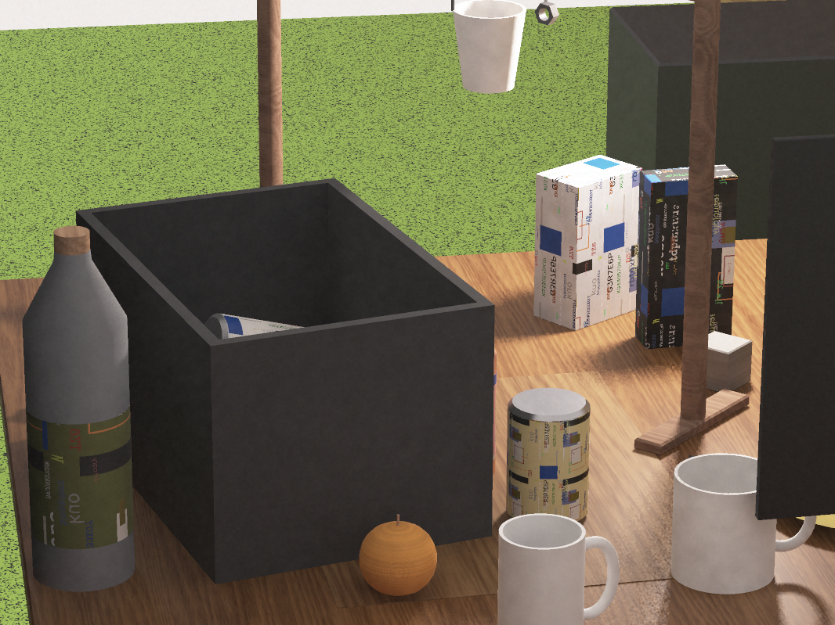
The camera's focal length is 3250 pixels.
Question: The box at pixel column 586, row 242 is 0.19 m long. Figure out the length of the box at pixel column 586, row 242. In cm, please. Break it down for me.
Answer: True size = 19.0 cm (as stated)
Answer: 19.0 cm
